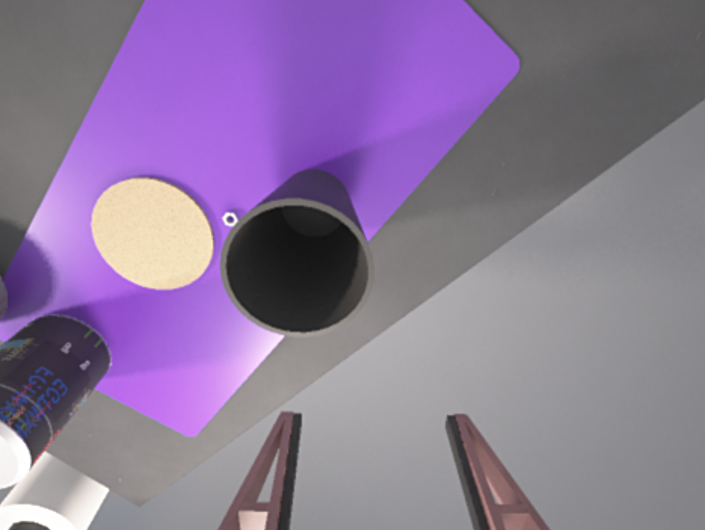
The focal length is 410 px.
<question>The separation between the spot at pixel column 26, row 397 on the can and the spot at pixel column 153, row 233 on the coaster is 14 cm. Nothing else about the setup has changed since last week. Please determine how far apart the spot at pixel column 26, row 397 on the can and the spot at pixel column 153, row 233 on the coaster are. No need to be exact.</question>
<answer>From what you told me, 14 cm.</answer>
